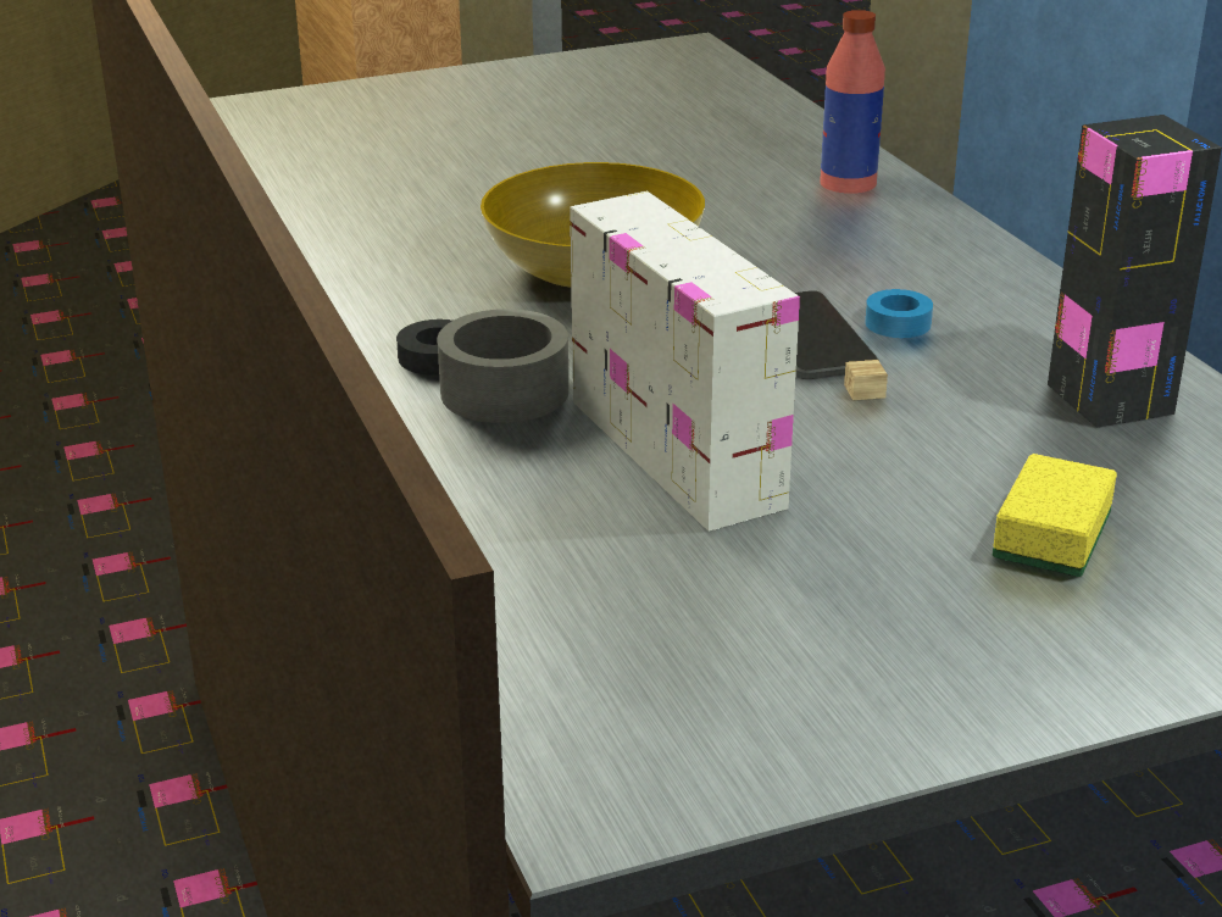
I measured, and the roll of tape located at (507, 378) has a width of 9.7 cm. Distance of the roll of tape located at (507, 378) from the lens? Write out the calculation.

Real size = 9.7 cm (from the question)
Edges: (439, 367), (567, 364)
Apparent size = √((567 − 439)² + (367 − 364)²) = 128 px
Focal length ≈ 1800 px
Depth = focal length × real size ÷ apparent size = 1800 × 9.7 ÷ 128 = 136.4 cm
